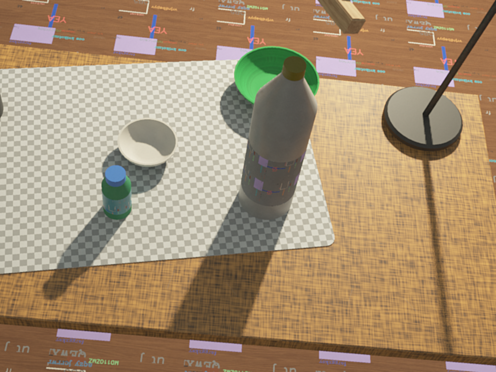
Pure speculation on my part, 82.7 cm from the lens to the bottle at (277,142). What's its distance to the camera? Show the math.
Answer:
True span ≈ 8.4 cm
Edge pixels: (249, 132), (307, 143)
Apparent span = √((307 - 249)² + (143 - 132)²) = 59 px
Focal length ≈ 770 px
Distance from the camera = focal length × true span / apparent span = 770 × 8.4 / 59 = 109.6 cm
